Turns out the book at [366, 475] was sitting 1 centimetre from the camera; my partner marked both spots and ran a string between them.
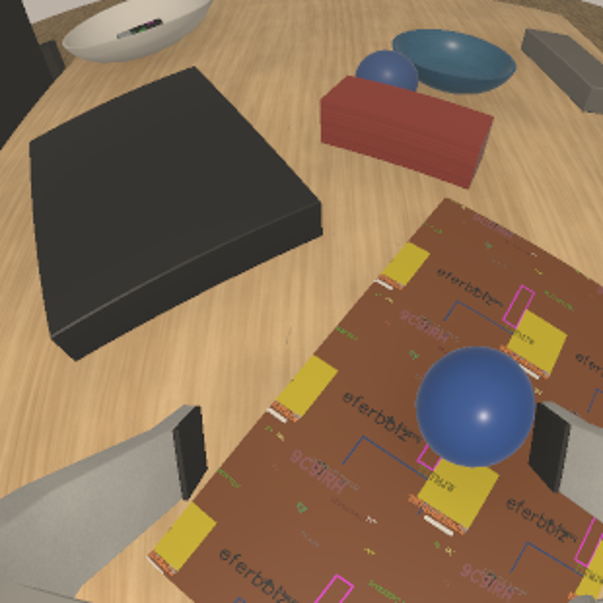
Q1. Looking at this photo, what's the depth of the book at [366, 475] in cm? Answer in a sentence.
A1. Roughly 13.9 centimetres. The 1 centimetre figure must have the wrong number or unit.

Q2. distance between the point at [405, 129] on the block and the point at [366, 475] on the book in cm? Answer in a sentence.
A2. The distance is about 19.1 centimetres.

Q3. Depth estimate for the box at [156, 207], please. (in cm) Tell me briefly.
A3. Roughly 21.6 centimetres.

